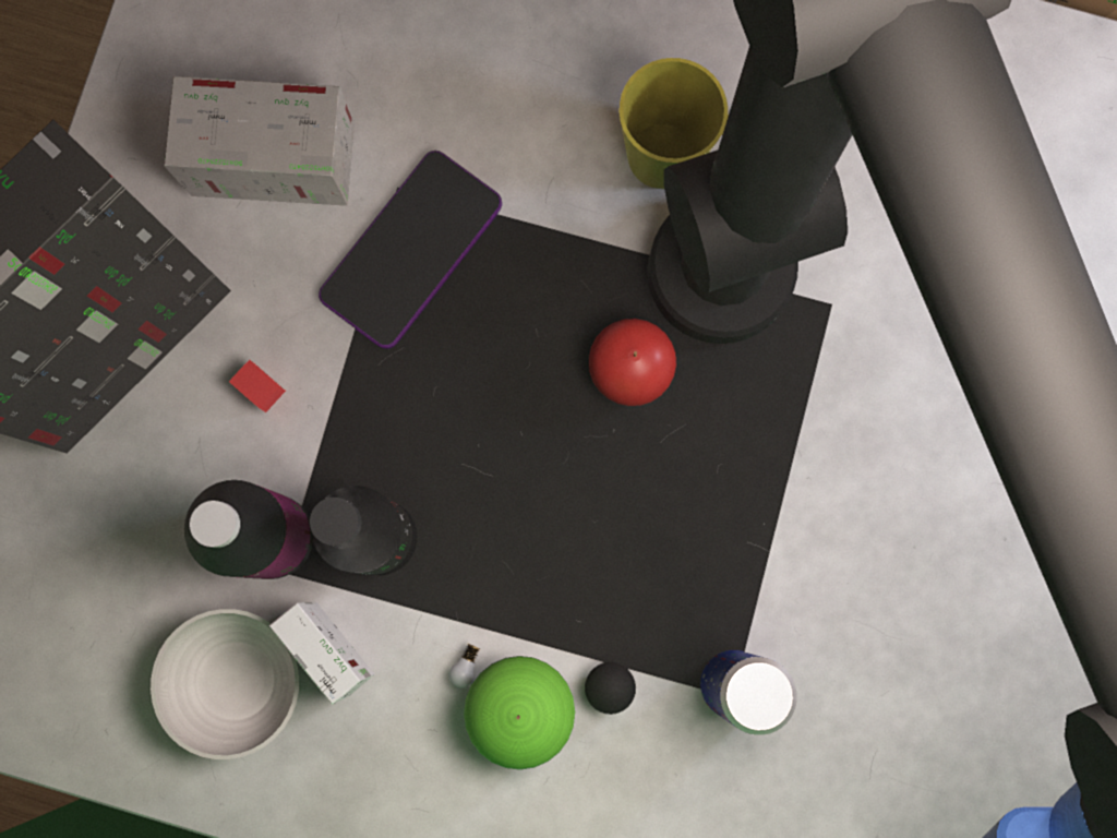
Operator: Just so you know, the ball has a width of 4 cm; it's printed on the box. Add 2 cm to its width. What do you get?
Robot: Going by the figure you gave, it's 6 cm.
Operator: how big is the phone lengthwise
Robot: The longest visible dimension of the phone is 16.7 cm.
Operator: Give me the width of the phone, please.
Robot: The physical width of the phone comes out to 8 cm.
